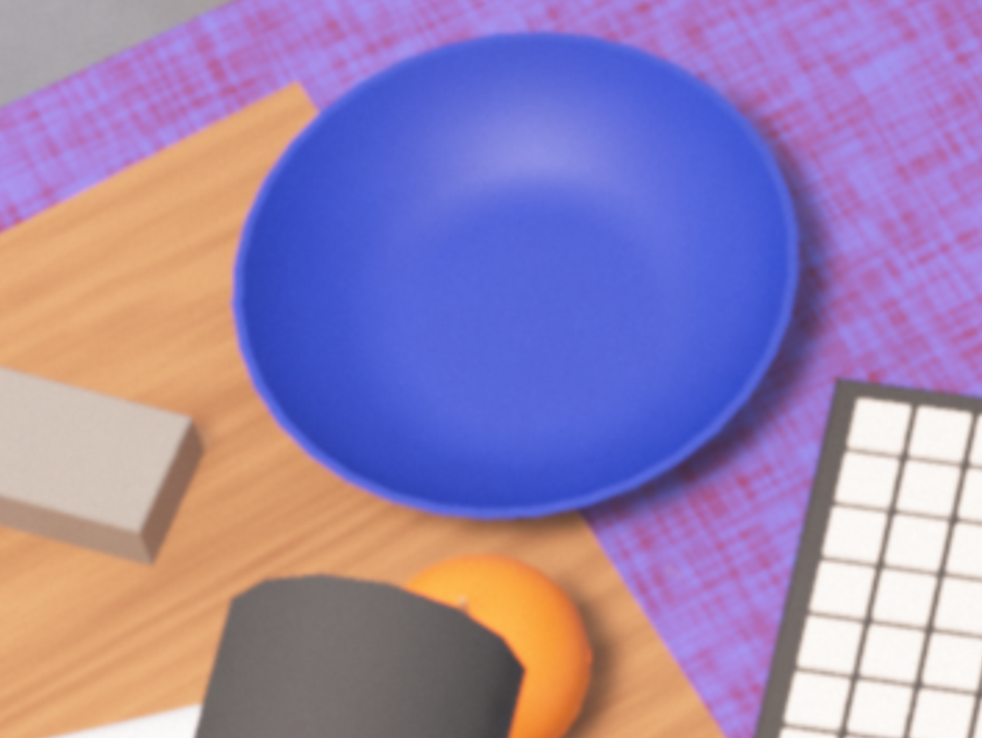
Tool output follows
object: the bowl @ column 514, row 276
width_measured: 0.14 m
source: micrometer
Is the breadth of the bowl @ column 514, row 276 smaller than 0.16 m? yes
